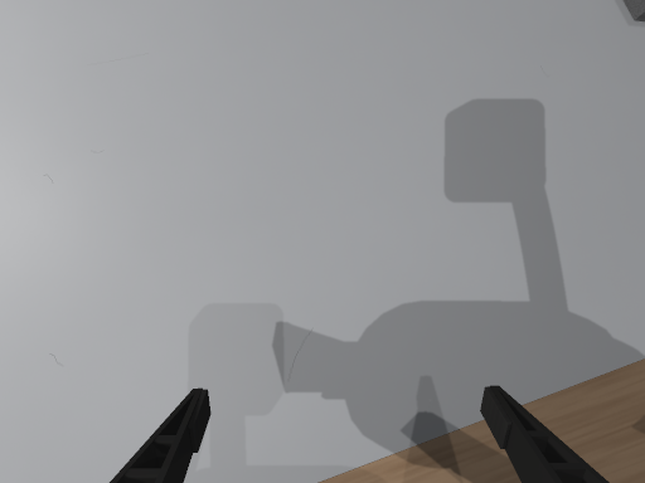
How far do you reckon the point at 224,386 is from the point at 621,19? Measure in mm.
Roughly 256 mm.
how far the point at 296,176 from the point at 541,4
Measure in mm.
Roughly 146 mm.
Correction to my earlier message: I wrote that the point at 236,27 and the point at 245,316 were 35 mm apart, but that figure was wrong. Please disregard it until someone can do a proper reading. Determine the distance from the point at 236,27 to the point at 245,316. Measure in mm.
That's roughly 140 mm.
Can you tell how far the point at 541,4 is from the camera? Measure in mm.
Close to 183 mm.
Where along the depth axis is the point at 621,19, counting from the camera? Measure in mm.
That's 182 mm.
